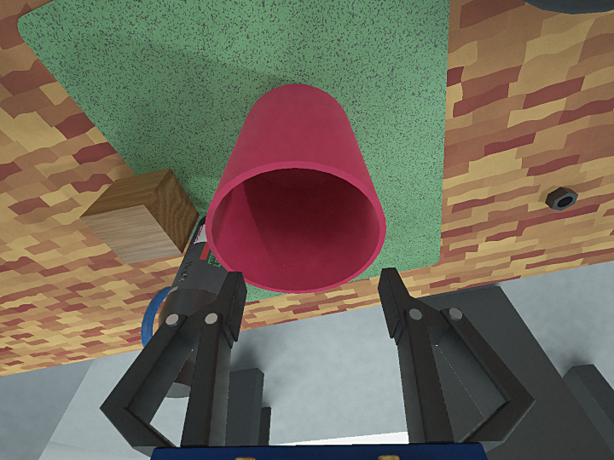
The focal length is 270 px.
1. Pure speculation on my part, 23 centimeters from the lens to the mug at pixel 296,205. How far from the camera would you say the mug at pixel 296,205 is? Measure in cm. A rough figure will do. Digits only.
22
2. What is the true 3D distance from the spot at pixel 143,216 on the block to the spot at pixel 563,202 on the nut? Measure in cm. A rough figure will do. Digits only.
37
